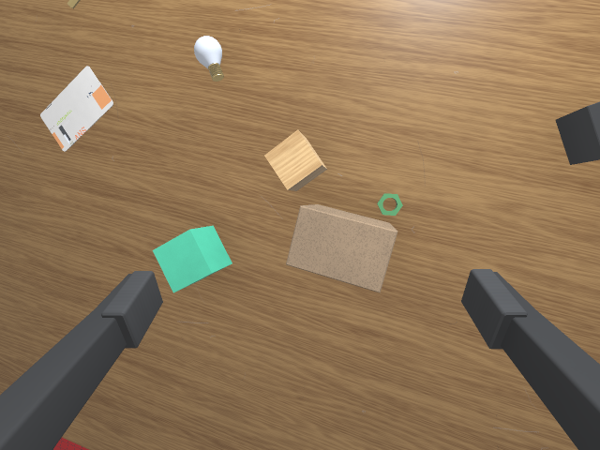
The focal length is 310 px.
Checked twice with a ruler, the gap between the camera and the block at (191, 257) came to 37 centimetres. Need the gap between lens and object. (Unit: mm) 370mm.
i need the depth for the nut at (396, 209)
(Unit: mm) 360mm.
